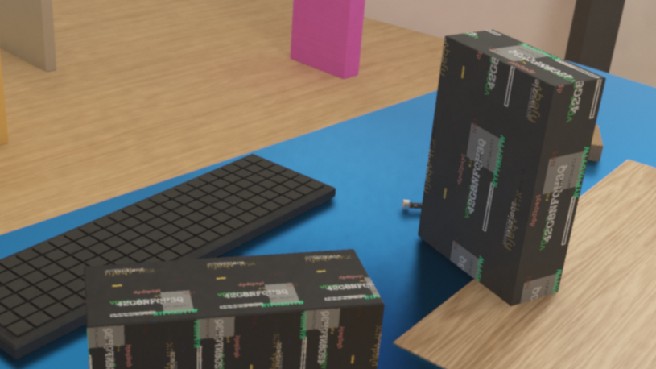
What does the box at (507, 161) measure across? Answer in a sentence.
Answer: The physical width of the box at (507, 161) comes out to 15.8 centimeters.
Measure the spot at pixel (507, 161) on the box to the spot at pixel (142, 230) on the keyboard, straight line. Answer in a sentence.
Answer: Measured point to point, the spot at pixel (507, 161) on the box and the spot at pixel (142, 230) on the keyboard are 36.6 centimeters apart.
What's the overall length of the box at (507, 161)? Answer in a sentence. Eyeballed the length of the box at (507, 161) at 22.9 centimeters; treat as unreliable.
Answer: The span of the box at (507, 161) along its longest direction is 23 centimeters.
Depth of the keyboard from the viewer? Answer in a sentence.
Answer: Measured from the camera, the keyboard is 94.5 centimeters away.
